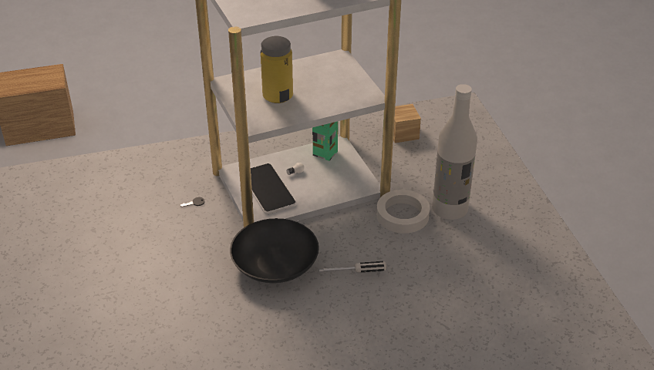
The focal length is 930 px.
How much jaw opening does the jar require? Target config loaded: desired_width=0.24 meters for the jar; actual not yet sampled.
I'd estimate 0.06 meters.
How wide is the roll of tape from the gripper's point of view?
Roughly 0.11 meters.
